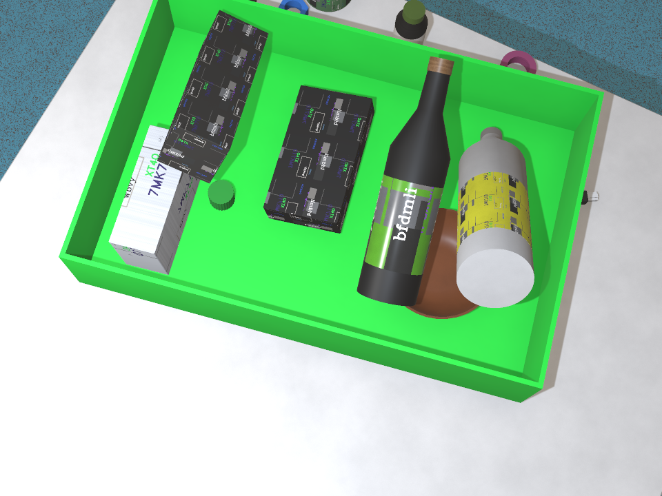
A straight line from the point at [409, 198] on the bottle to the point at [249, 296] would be 26.7 cm long.
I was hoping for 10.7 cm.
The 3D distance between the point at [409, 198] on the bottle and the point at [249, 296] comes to 26.7 cm.
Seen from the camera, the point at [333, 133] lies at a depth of 133 cm.
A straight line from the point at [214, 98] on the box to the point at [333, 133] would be 19 cm long.
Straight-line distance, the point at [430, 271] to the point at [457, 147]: 18.5 cm.
